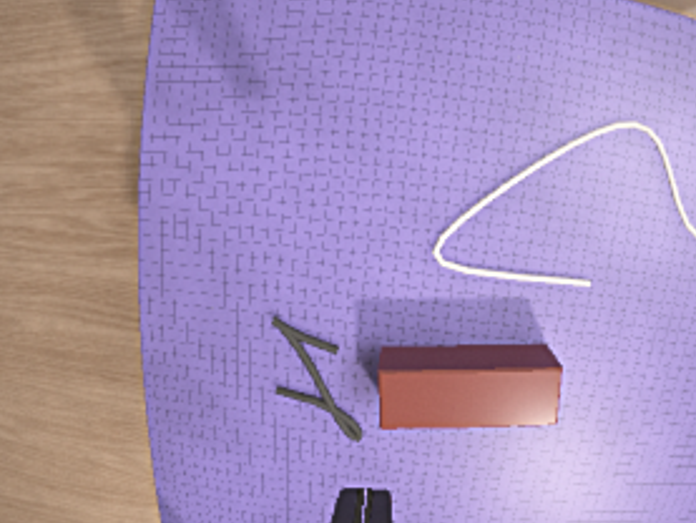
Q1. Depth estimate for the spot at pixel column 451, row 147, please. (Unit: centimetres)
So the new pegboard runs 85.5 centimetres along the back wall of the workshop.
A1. 28.8 centimetres.

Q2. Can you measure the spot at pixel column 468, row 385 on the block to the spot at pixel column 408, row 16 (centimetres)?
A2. 19.8 centimetres.

